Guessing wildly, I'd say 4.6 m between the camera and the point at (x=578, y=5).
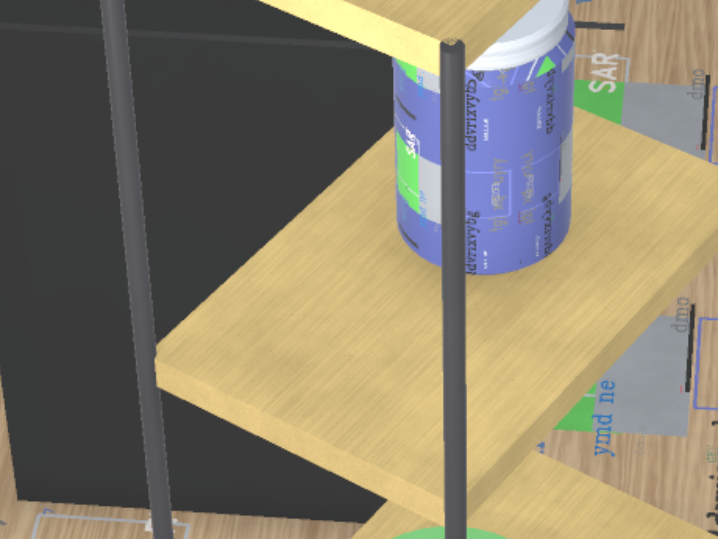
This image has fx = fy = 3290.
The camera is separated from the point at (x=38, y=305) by 3.17 m.
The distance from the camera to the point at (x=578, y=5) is 3.96 m.
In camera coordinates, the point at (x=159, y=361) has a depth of 1.5 m.
